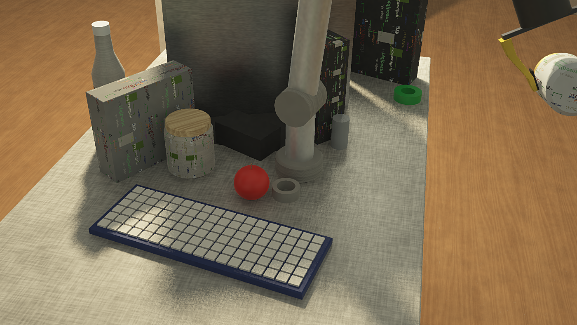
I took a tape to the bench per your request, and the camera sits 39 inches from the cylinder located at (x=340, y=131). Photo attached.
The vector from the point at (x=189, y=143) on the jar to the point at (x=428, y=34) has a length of 92.4 inches.
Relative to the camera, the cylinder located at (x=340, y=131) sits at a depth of 39 inches.
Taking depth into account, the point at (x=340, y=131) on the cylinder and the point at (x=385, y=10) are 12.1 inches apart.
